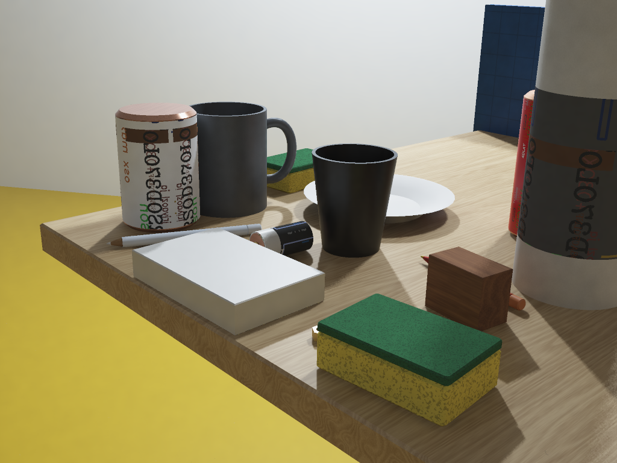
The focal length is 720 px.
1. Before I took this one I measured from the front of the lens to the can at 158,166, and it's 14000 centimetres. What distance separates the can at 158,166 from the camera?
Roughly 64.7 centimetres. The 14000 centimetres figure must have the wrong number or unit.
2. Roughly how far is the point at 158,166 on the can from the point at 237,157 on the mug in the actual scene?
8.4 centimetres
